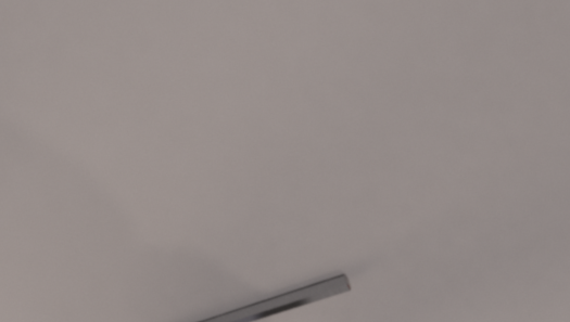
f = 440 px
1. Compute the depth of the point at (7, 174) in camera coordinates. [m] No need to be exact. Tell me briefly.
Depth: 0.09 m.
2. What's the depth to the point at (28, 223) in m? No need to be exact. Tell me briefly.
That's 0.1 m.
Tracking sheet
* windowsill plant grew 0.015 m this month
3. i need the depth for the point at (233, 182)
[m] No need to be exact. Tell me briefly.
It's about 0.1 m away.
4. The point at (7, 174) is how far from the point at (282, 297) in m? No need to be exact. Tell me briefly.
0.07 m
